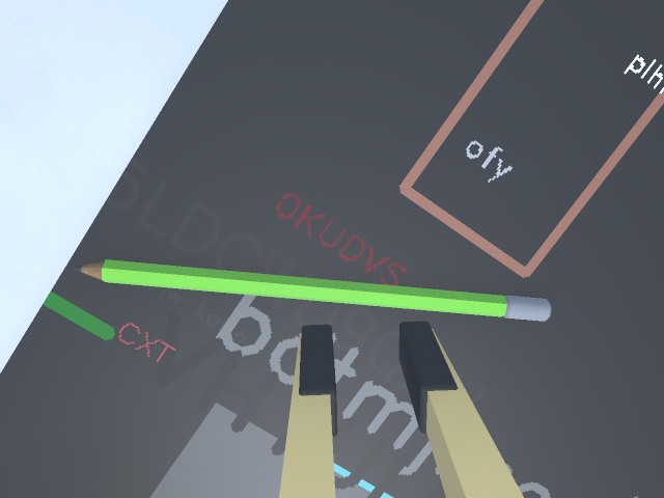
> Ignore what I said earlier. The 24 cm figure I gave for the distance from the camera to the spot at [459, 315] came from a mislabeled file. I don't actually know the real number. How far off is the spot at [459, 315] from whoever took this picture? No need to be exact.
19 cm
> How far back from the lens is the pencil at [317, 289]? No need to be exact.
18 cm
